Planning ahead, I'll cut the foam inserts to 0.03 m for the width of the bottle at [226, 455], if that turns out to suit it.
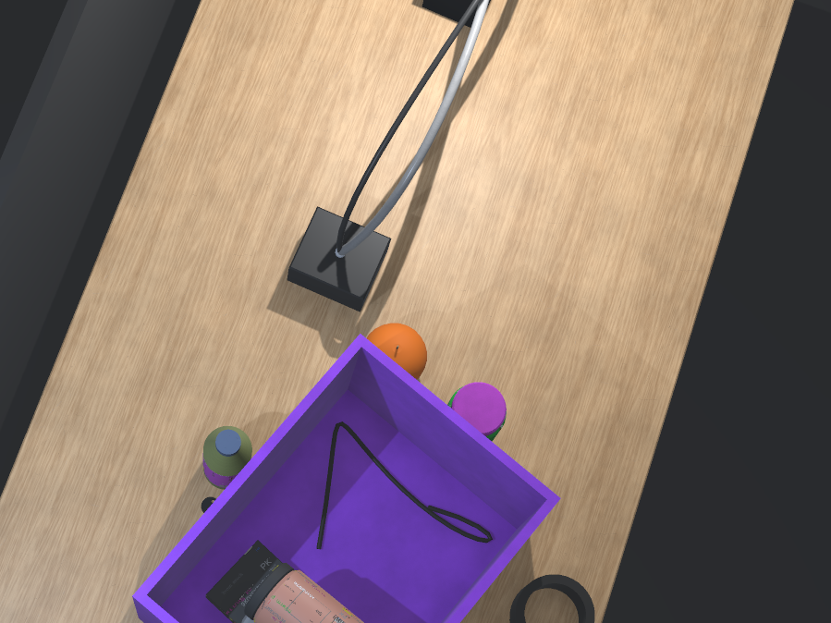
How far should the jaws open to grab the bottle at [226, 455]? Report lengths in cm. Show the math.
Depth ≈ 226.3 cm
Opposite edges: (206, 439), (241, 469)
Size in pixels = √((241 − 206)² + (469 − 439)²) = 46 px
Focal length ≈ 1900 px
Physical size = depth × size in pixels / focal length = 226.3 × 46 / 1900 = 5.5 cm
